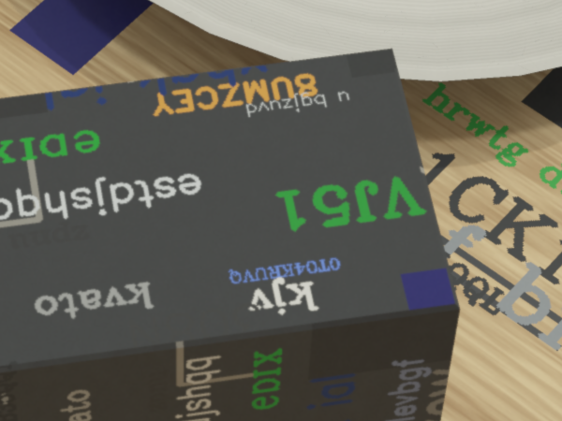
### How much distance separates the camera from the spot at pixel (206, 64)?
670 mm

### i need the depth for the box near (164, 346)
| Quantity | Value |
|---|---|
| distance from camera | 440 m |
About 435 mm, going by the photo. Is 440 m a typo?

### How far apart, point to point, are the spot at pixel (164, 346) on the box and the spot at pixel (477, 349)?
201 mm

